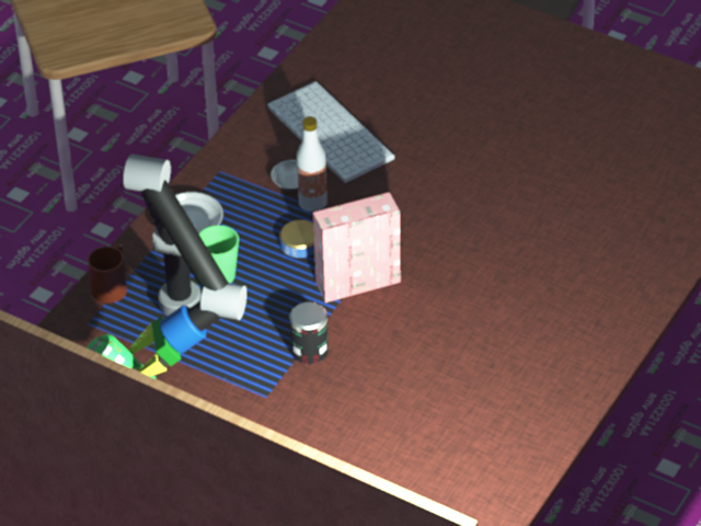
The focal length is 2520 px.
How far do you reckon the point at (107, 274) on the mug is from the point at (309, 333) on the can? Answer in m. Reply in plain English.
The distance is about 0.45m.
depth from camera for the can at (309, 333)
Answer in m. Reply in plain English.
4.98m from the camera.
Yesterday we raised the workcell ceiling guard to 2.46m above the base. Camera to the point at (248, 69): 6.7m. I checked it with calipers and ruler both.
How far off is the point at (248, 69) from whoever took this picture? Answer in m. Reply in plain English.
That's 6.7m.
